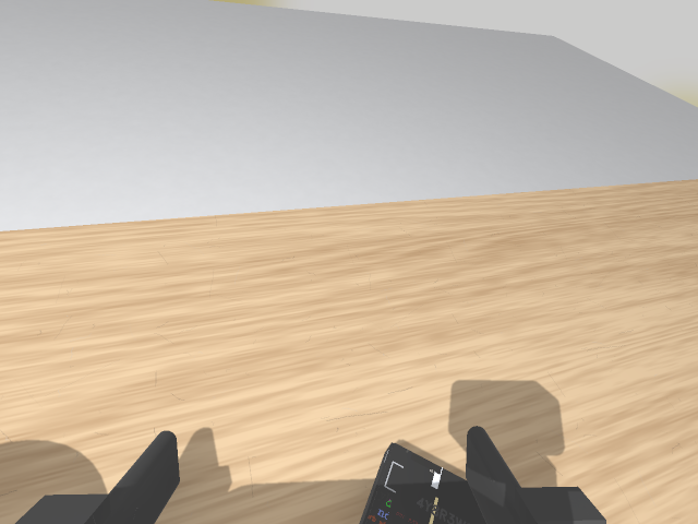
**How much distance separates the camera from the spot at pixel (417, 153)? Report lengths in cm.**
206.5

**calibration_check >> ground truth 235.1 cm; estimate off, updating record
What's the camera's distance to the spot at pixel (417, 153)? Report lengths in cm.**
235.1

